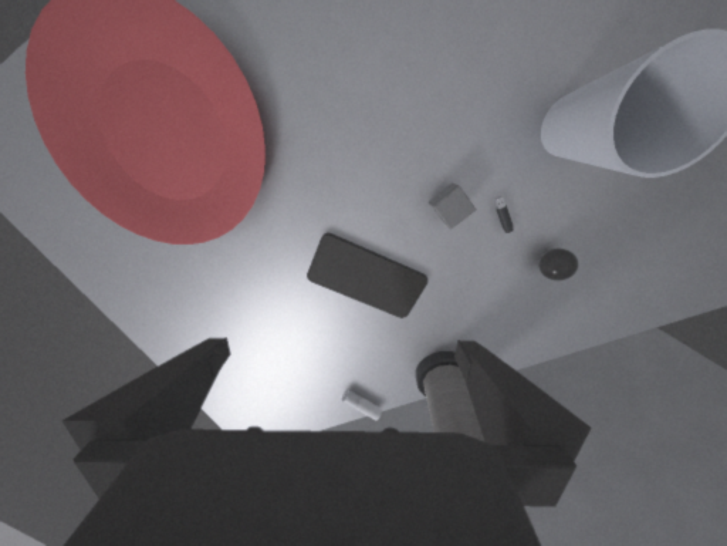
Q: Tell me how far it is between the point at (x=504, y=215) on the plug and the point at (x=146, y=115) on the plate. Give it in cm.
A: Straight line: 41 centimeters.
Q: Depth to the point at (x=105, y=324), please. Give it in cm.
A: Roughly 152 centimeters.
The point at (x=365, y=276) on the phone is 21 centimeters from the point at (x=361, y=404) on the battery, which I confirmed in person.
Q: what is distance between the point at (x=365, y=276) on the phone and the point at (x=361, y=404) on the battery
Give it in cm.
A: Straight line: 21 centimeters.
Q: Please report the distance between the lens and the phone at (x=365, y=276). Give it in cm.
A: It's 32 centimeters away.
